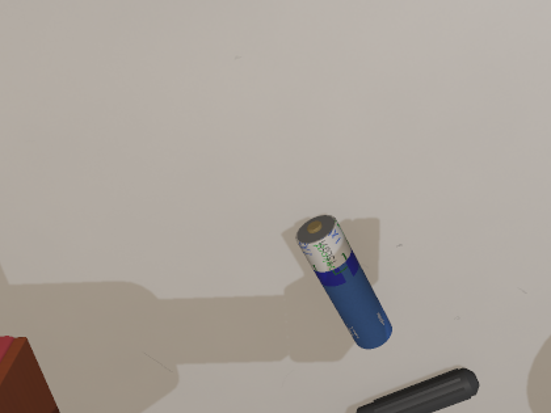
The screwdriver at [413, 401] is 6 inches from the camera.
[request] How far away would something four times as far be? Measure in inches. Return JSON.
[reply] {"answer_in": 24}
